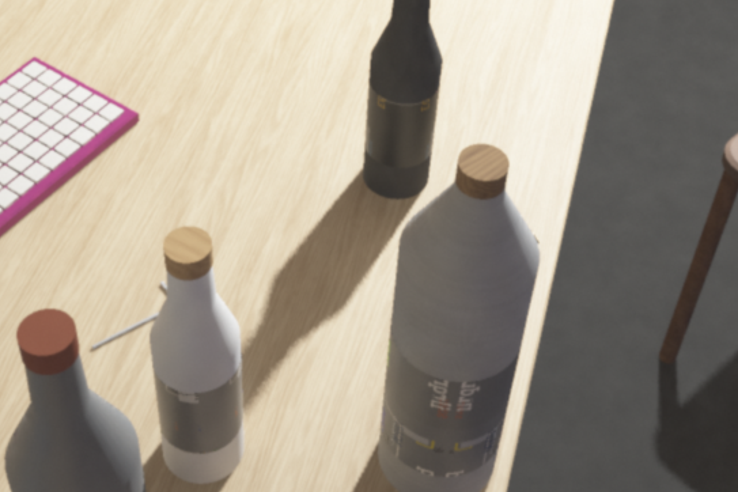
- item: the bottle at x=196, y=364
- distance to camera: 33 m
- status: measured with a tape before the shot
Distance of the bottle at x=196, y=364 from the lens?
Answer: I think there's been a mix-up: it looks like 33.4 inches, not 33 m.
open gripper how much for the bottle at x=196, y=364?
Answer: 2.3 inches
